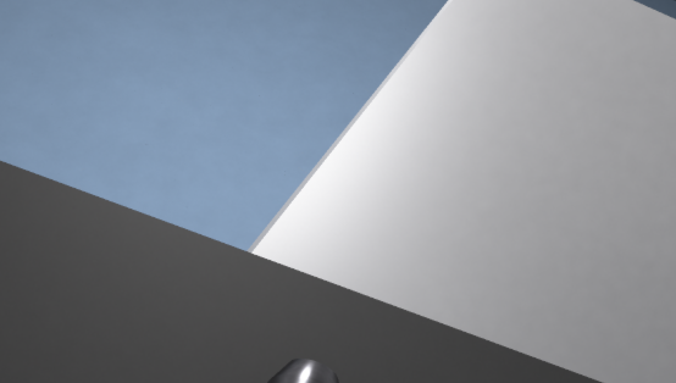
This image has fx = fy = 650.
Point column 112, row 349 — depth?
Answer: 163 mm
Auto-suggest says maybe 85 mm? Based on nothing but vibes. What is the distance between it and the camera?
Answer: 163 mm
